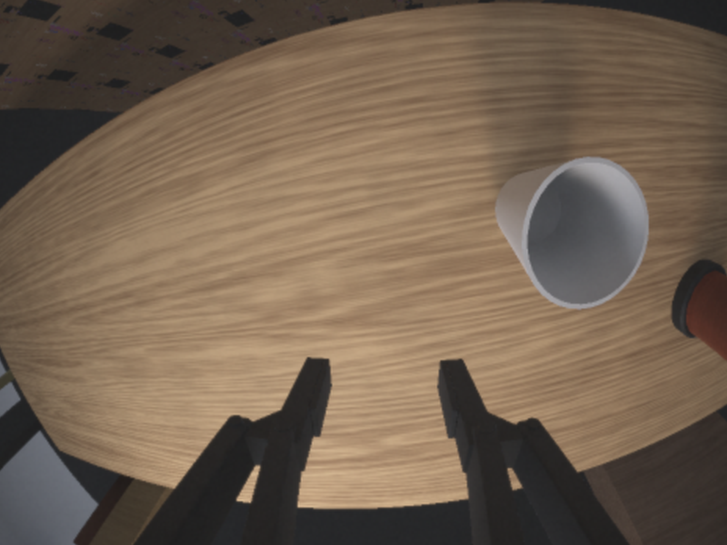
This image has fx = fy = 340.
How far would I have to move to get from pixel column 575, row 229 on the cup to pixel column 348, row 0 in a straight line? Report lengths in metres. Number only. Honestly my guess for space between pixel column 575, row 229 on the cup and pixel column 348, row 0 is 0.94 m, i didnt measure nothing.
0.81

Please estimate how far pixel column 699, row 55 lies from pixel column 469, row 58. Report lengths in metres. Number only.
0.27

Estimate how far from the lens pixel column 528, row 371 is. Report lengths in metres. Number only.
0.29

